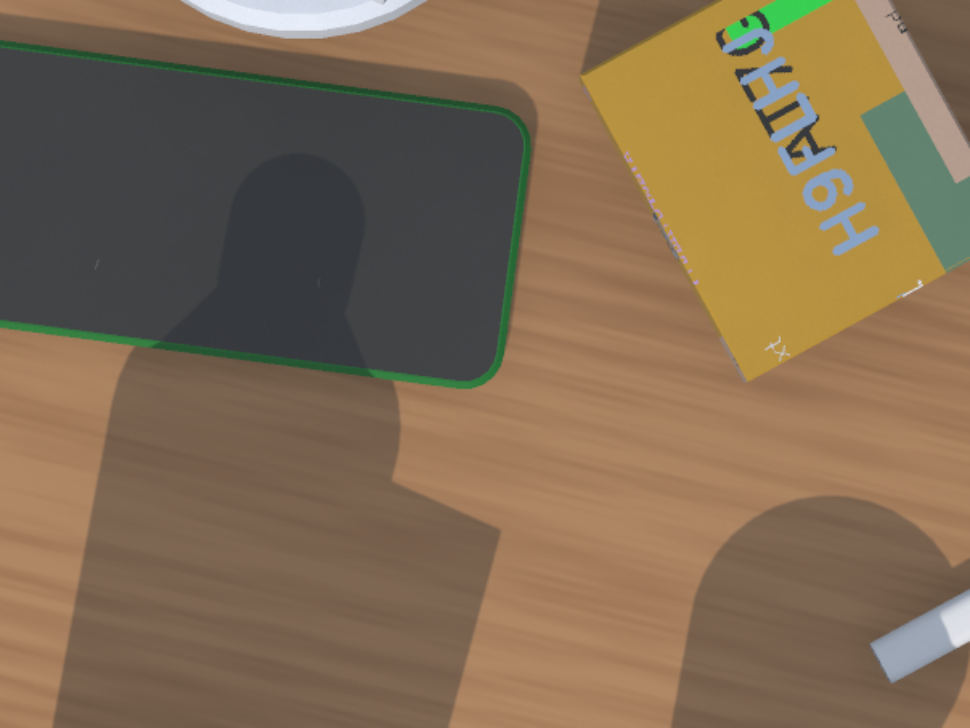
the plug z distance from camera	141 cm.
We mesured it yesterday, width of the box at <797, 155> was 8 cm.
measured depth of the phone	144 cm.
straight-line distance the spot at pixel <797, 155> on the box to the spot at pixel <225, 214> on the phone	15 cm.
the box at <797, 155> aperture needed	8 cm.
